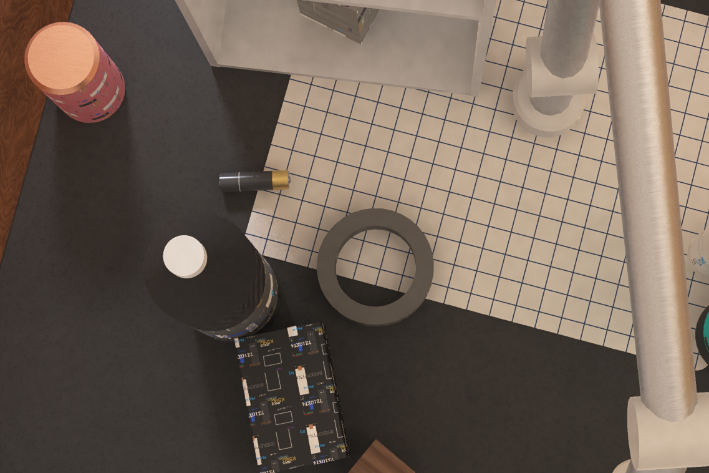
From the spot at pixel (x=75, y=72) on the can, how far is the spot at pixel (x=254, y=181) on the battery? about 0.2 meters
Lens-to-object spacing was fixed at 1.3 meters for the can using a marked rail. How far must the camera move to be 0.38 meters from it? 0.92 meters
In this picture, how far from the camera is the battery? about 1.4 meters
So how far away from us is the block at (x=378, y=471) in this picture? about 1.33 meters
